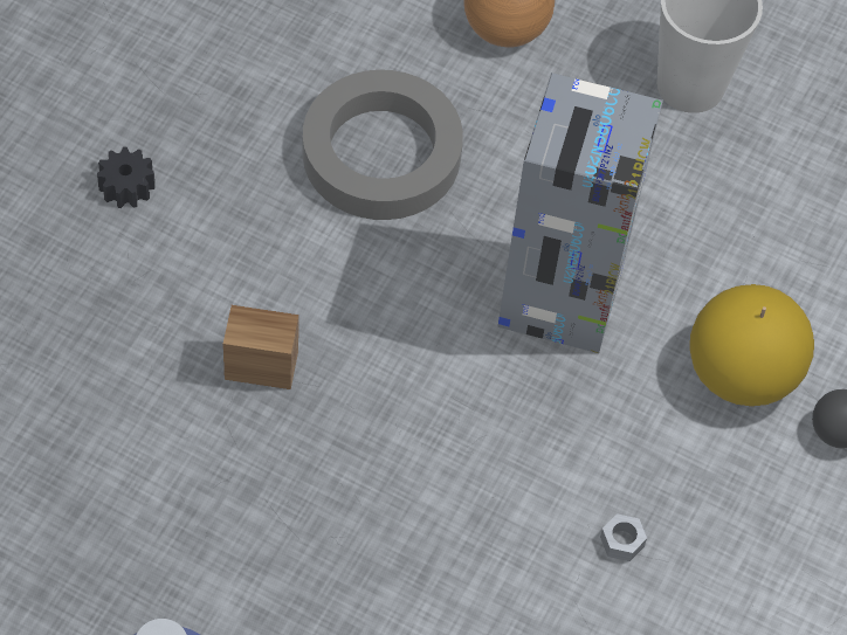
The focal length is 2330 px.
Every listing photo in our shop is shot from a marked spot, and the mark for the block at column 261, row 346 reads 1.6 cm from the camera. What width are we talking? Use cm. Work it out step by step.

1.6 cm can't be right, so I'll go by the picture.
Distance ≈ 155.2 cm
Endpoints: (223, 341), (297, 352)
Size in pixels = sqrt((297 - 223)^2 + (352 - 341)^2) = 75 px
Real size = distance * size in pixels / focal length = 155.2 * 75 / 2330 = 5.0 cm
